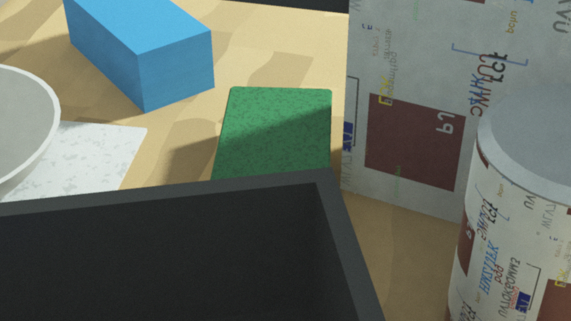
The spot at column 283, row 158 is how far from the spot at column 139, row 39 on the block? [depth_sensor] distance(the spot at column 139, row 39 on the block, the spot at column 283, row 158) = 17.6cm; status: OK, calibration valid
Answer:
17.6cm
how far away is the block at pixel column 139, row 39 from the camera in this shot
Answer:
Around 61.9cm
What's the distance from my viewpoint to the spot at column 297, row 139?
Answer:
Around 53.6cm
